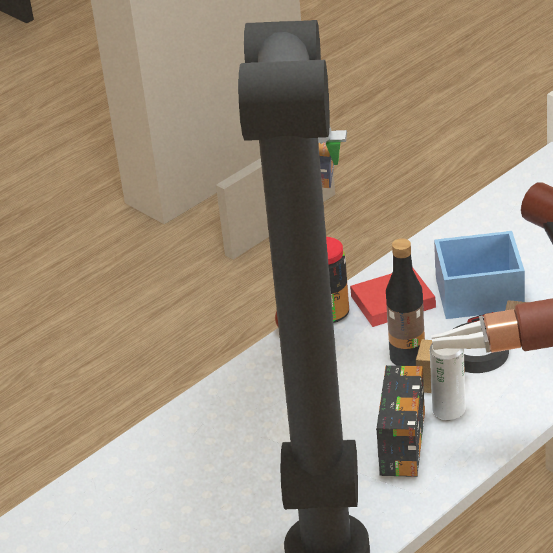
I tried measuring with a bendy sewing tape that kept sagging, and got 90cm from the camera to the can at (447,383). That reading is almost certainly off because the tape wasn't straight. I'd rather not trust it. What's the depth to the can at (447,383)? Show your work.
Actual size ≈ 5.2 cm
Edge pixels: (431, 382), (464, 380)
Size in the image = √((464 - 431)² + (382 - 380)²) = 33 px
Focal length ≈ 1790 px
Depth = focal length × actual size / size in the image = 1790 × 5.2 / 33 = 282.1 cm
